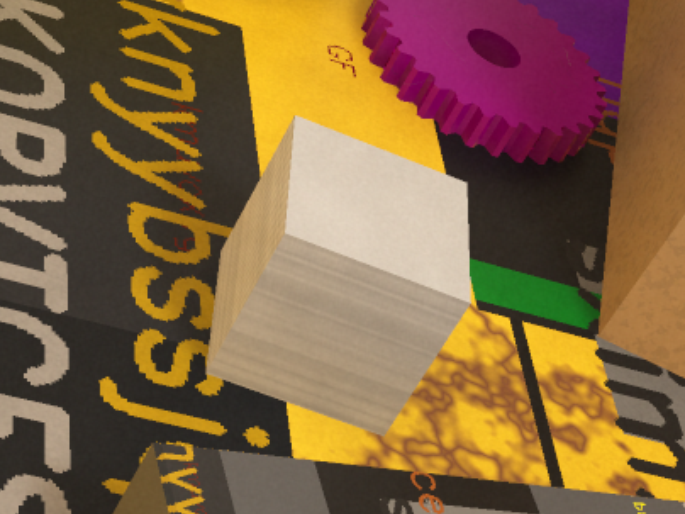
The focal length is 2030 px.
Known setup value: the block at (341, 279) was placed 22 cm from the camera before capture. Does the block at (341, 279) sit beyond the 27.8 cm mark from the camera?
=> No
